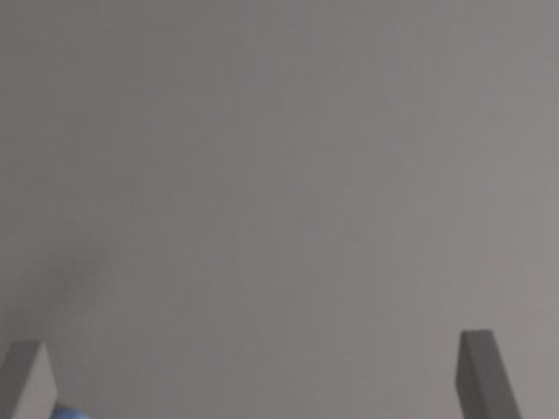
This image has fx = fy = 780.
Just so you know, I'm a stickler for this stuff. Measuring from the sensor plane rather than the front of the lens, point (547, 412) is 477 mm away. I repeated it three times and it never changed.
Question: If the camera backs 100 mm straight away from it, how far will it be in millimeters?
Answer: 577 mm

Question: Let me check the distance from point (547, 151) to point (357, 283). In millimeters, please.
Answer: 139 mm

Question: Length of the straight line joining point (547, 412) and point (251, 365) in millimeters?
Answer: 182 mm

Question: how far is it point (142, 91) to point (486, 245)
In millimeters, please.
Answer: 225 mm

